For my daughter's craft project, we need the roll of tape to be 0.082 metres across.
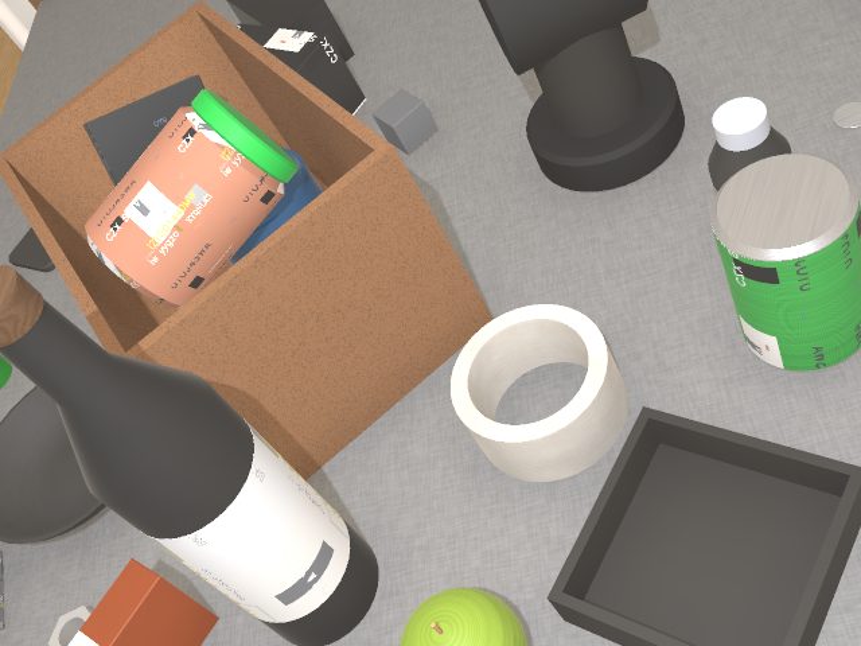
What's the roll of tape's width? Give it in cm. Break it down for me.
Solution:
Depth: about 60.0 cm
Endpoints: (473, 438), (607, 348)
Apparent size = sqrt((607 - 473)^2 + (438 - 348)^2) = 161 px
Focal length: about 1030 px
Actual size = depth * apparent size / focal length = 60.0 * 161 / 1030 = 9.4 cm
